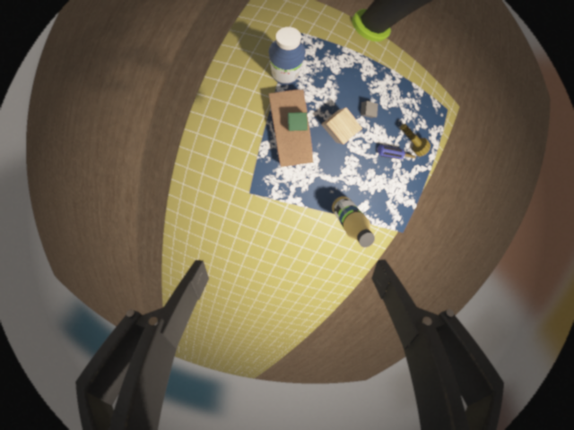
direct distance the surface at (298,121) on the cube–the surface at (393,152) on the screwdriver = 22.6 cm
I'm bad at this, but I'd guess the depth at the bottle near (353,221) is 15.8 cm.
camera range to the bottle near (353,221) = 32.8 cm
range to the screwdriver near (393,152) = 35.8 cm
